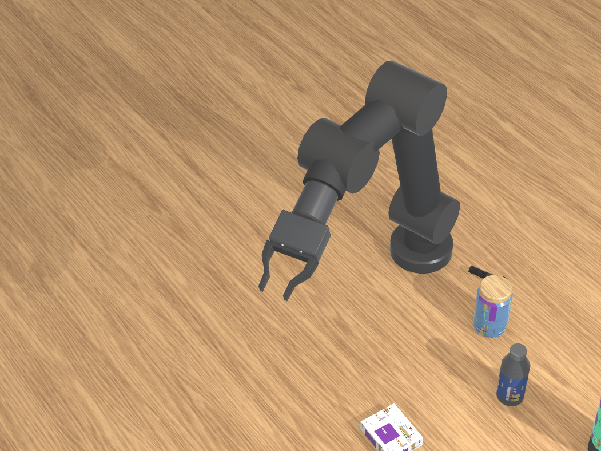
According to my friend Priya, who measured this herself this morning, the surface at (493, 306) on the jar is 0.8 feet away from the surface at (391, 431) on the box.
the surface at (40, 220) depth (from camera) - 6.6 feet.
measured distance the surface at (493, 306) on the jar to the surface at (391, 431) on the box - 0.8 feet.
